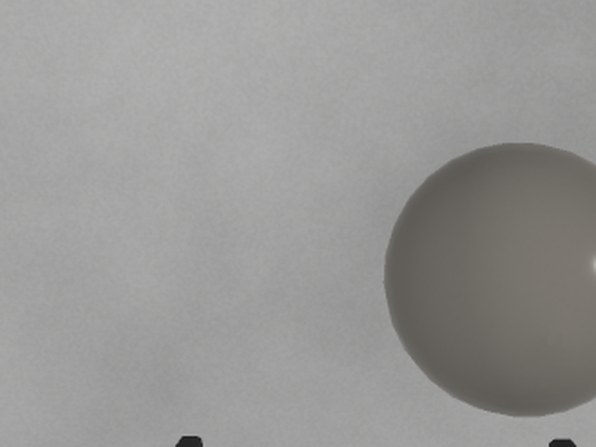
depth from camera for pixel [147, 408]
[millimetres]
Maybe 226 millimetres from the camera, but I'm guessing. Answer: 184 millimetres.
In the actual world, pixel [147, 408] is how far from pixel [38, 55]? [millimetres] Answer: 68 millimetres.
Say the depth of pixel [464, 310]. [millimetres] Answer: 135 millimetres.
